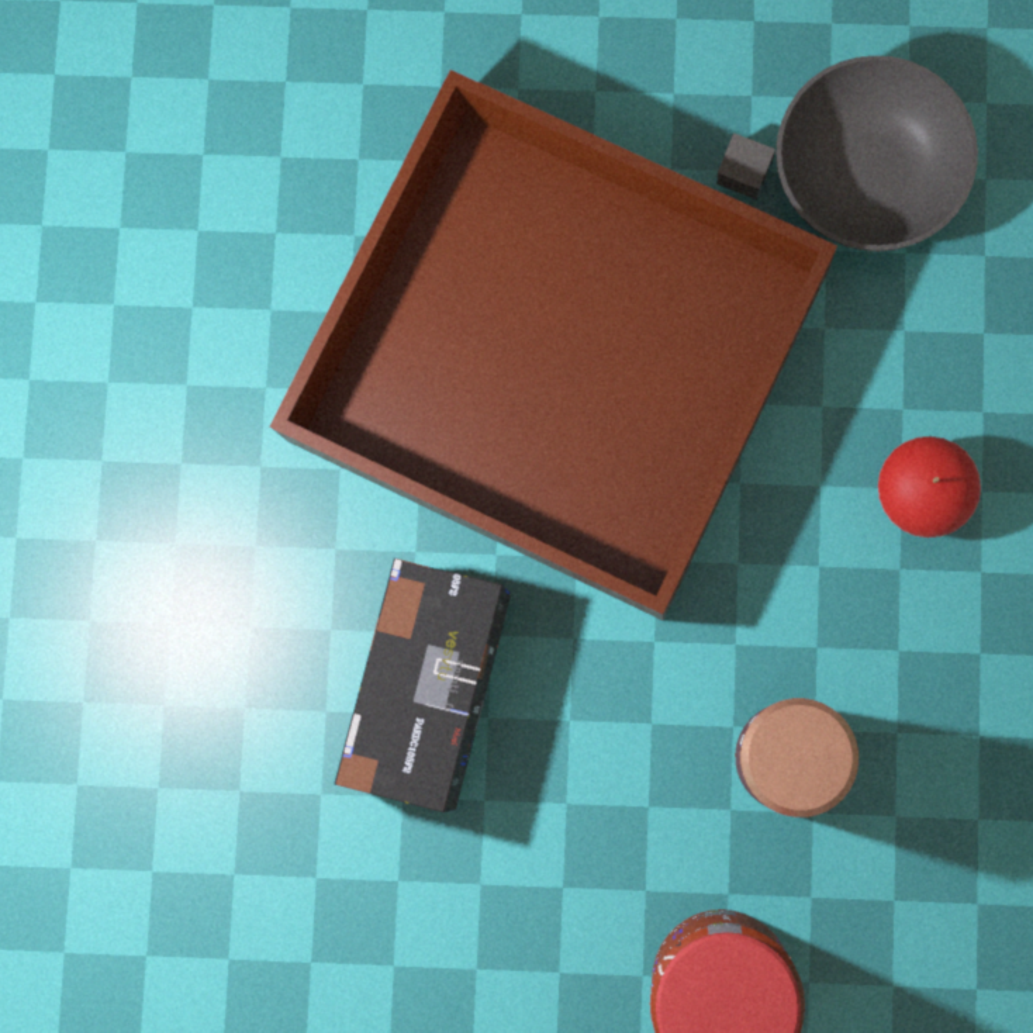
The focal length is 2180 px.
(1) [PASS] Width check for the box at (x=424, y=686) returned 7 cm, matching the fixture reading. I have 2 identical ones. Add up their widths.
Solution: 14 cm
